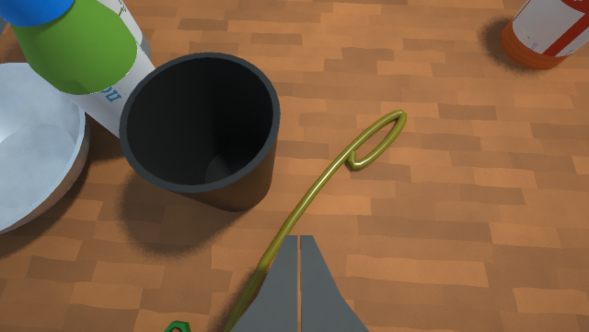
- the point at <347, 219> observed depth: 7.3 inches.
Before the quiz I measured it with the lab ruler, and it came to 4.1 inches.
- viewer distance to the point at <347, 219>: 4.1 inches.
